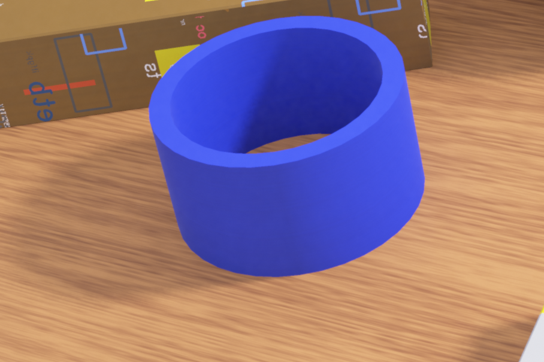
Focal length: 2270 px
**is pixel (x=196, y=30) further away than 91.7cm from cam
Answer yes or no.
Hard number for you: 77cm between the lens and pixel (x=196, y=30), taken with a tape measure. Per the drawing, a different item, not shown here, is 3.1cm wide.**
no

